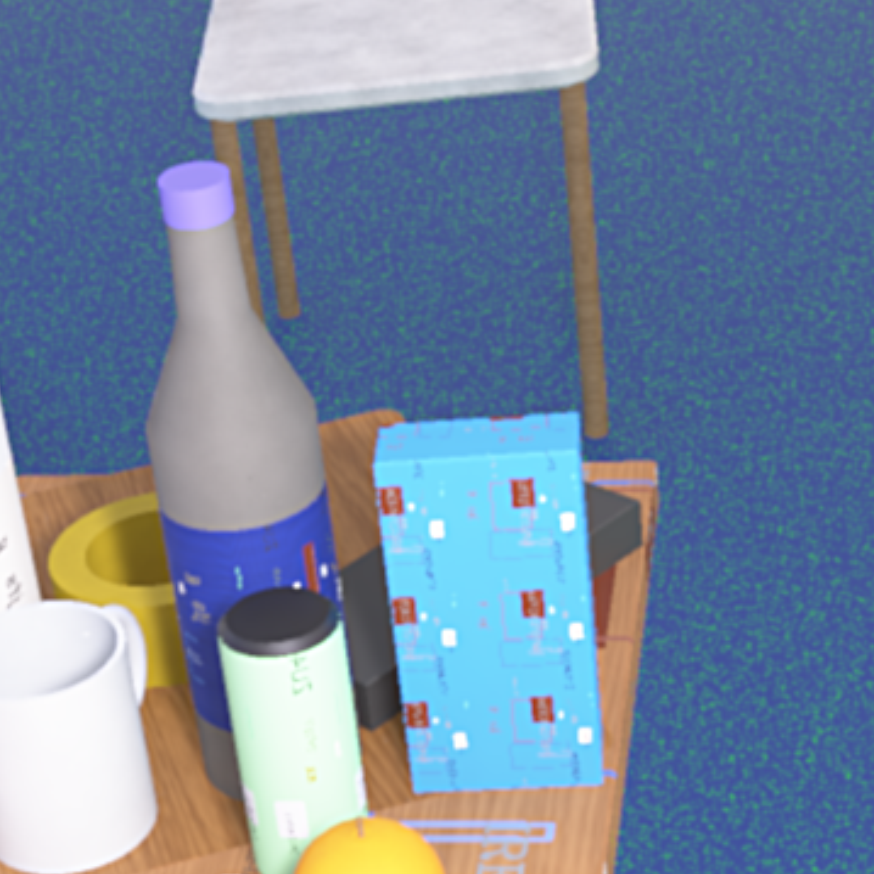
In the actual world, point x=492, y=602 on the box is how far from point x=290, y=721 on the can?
I'd say 113 millimeters.
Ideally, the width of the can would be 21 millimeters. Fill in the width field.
Approximately 52 millimeters.
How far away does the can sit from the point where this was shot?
Looks like 1177 millimeters.
